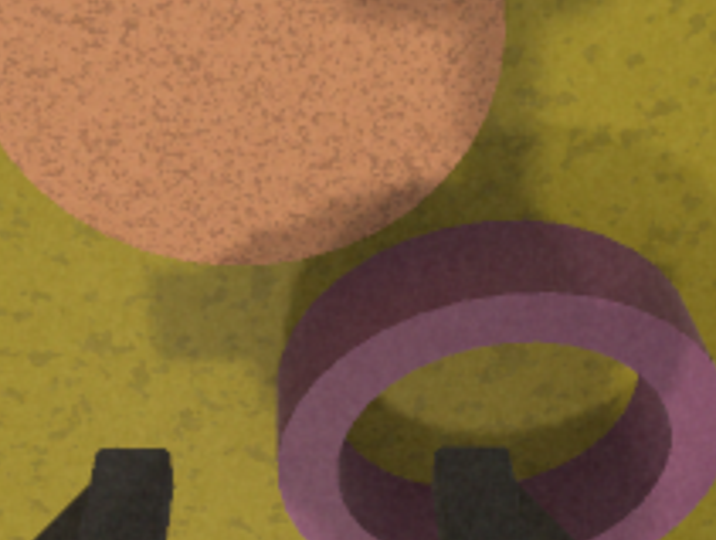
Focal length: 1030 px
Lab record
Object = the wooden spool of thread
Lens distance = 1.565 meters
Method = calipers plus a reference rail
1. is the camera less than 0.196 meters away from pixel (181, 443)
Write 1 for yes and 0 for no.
0
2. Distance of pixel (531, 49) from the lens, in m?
0.197
